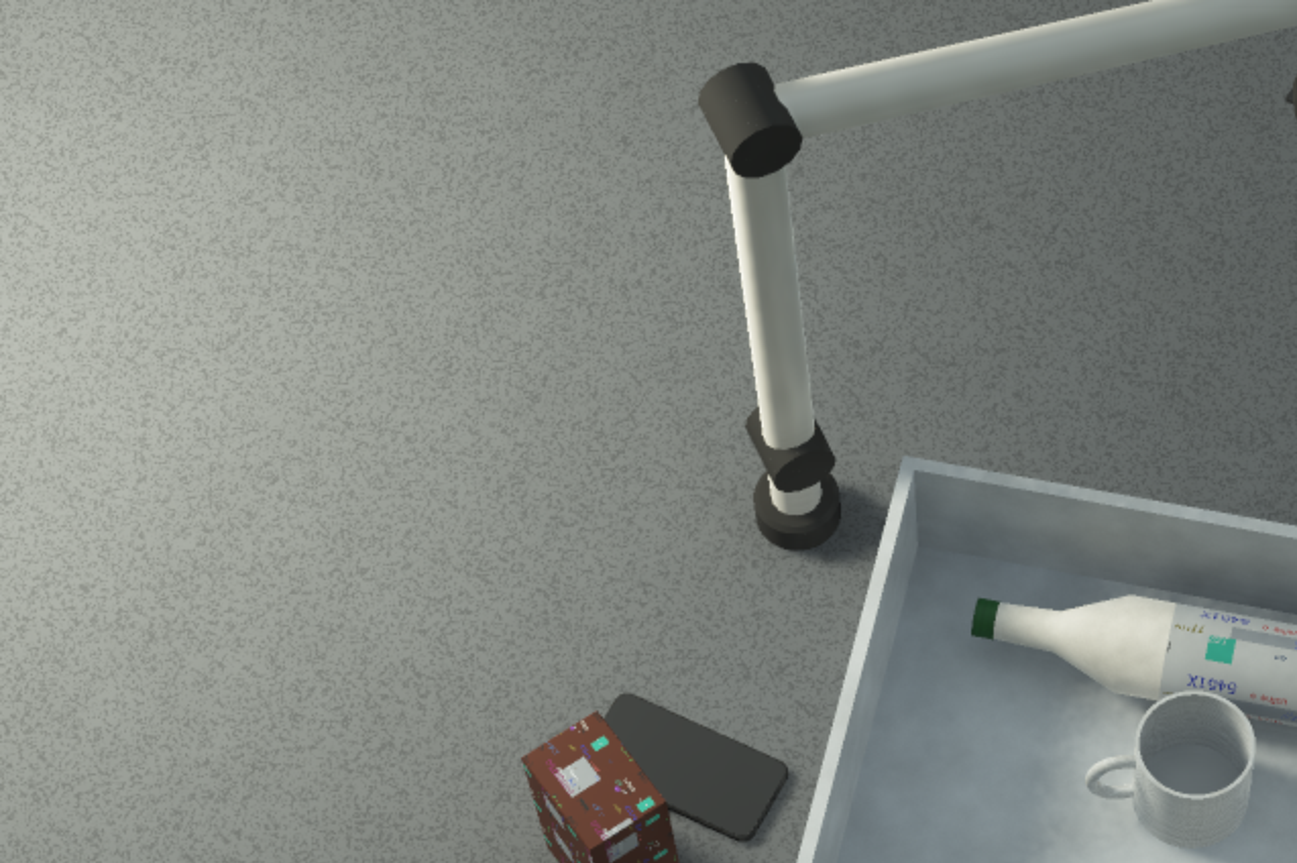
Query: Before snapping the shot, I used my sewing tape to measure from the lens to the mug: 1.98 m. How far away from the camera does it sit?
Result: The depth is 1.98 m.
